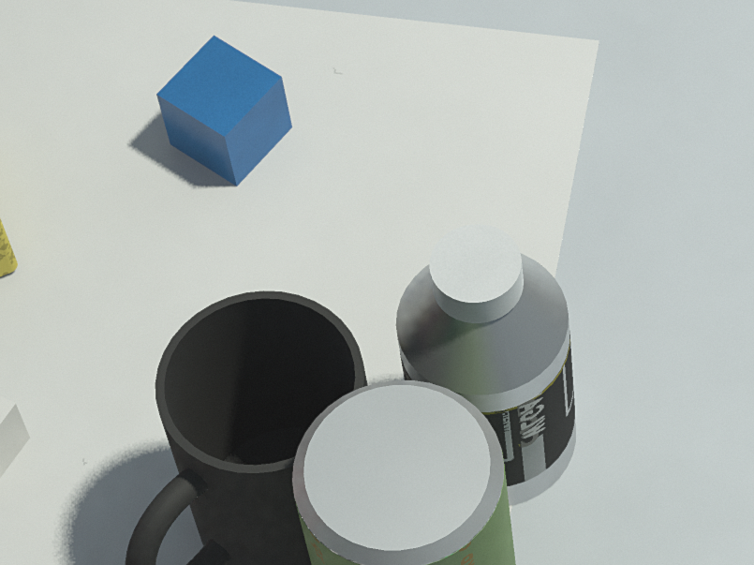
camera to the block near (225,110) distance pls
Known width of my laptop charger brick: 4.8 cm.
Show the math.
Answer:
Physical size ≈ 4.6 cm
Opposite edges: (181, 68), (269, 150)
Size in the image = √((269 - 181)² + (150 - 68)²) = 120 px
Focal length ≈ 2820 px
Depth = focal length · physical size / size in the image = 2820 · 4.6 / 120 = 108.1 cm
